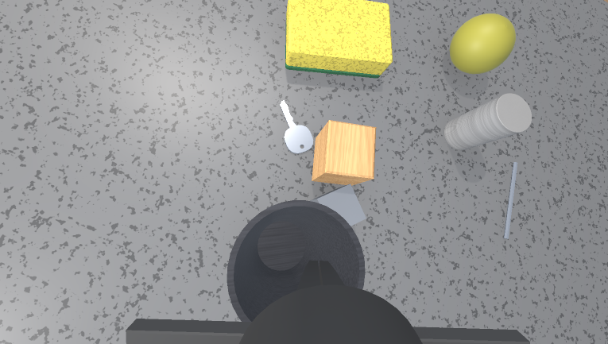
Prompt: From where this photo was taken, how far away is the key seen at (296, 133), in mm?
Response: Roughly 242 mm from the viewpoint.

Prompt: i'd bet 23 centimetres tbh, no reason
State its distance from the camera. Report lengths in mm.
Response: Depth: 242 mm.

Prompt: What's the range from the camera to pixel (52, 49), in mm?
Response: Looks like 221 mm.

